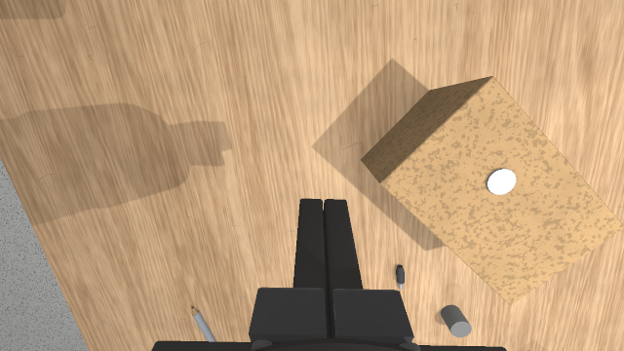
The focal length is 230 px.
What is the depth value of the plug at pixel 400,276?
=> ~29.6 centimetres
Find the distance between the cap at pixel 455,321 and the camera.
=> ~29.3 centimetres
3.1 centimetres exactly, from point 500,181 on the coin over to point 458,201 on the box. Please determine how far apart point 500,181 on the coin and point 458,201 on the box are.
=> 3.1 centimetres
